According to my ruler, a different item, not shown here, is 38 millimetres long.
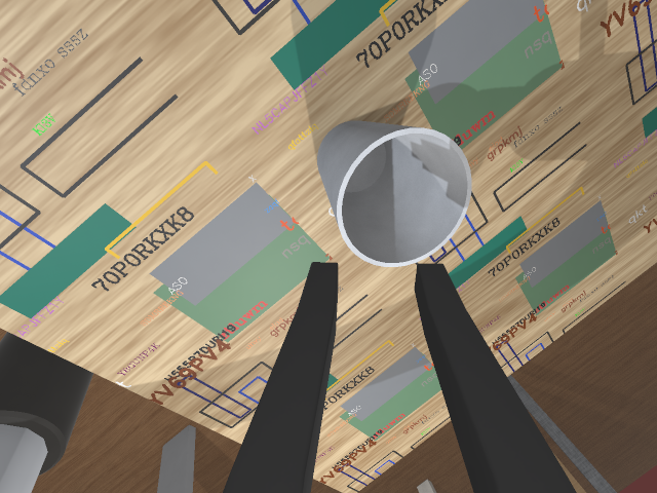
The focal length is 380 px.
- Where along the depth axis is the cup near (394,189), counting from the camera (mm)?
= 296
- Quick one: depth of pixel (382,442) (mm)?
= 499
